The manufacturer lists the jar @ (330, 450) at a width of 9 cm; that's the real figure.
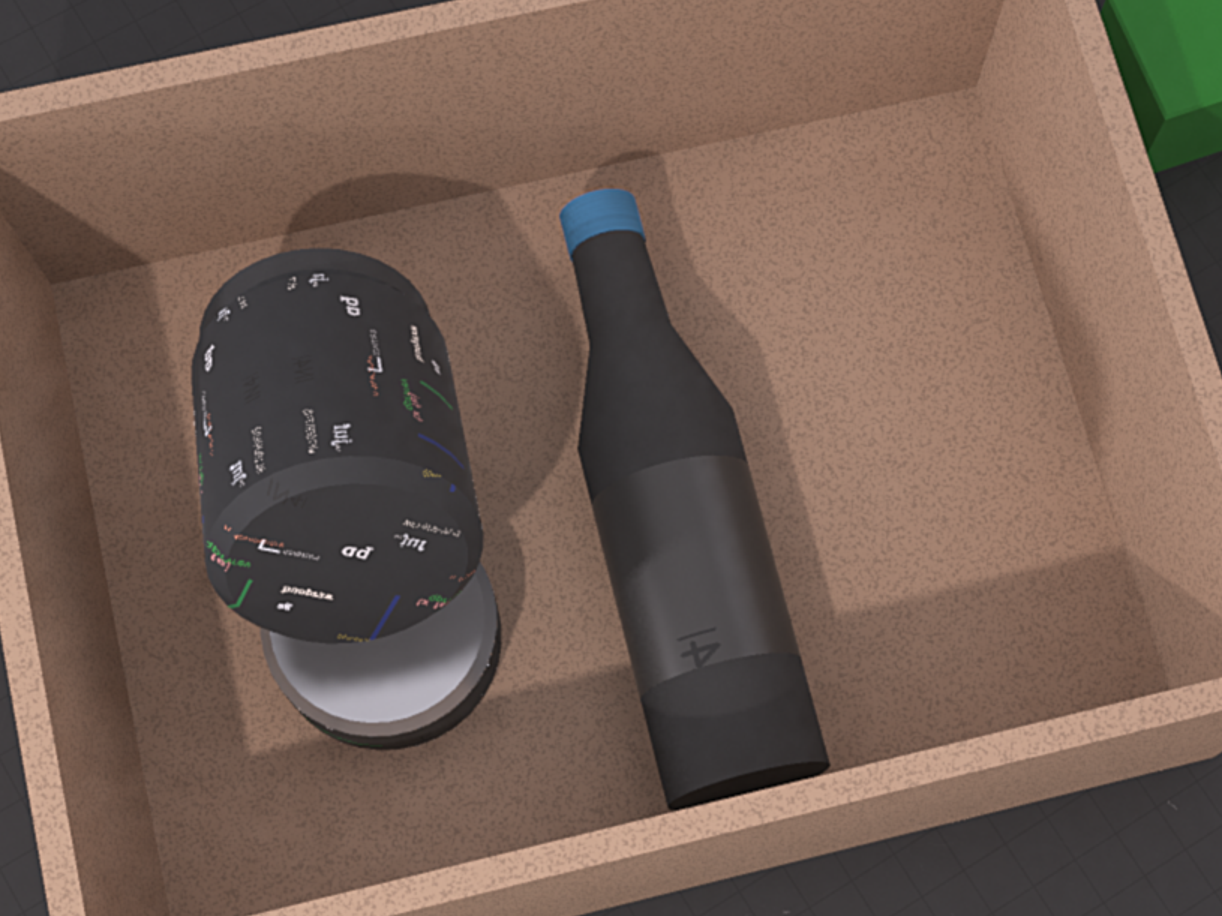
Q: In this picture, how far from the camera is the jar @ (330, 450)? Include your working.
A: True span = 9.0 cm (as stated)
Edge pixels: (196, 455), (464, 435)
Apparent span = sqrt((464 - 196)^2 + (455 - 435)^2) = 269 px
Focal length: about 1900 px
Distance from the camera = focal length * true span / apparent span = 1900 * 9.0 / 269 = 63.6 cm
